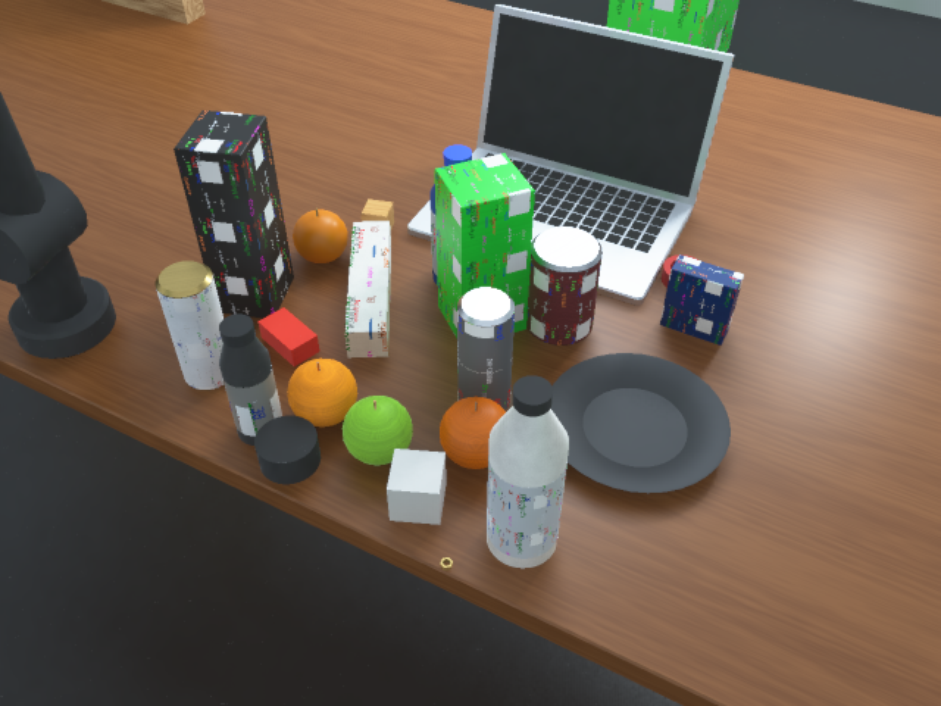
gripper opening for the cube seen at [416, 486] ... 0.049 m
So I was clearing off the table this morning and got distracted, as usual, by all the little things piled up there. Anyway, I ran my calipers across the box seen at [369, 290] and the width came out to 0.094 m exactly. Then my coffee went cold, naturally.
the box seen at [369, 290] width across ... 0.094 m
